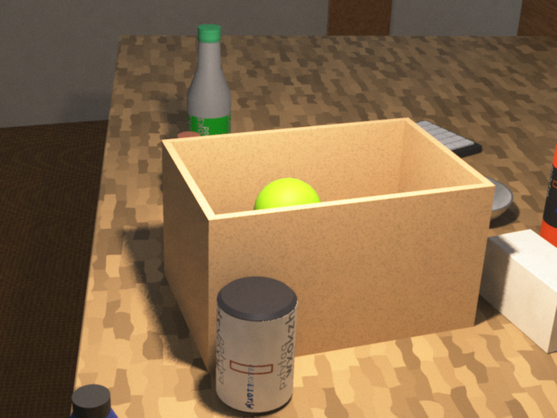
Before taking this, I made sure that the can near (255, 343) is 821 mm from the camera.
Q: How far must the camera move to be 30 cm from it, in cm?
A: 52.1 cm
